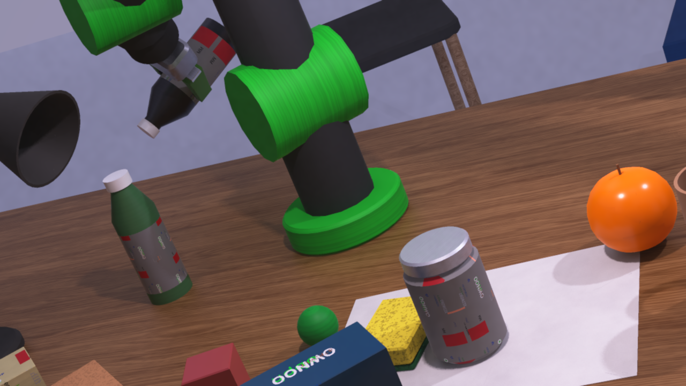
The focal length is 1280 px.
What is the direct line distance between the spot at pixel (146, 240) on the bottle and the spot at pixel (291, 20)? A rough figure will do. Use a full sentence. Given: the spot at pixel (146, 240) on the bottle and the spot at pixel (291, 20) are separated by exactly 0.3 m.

Taking depth into account, the spot at pixel (146, 240) on the bottle and the spot at pixel (291, 20) are 0.3 m apart.

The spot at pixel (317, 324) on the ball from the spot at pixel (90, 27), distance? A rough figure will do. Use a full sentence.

A string stretched from the spot at pixel (317, 324) on the ball to the spot at pixel (90, 27) would measure 0.52 m.

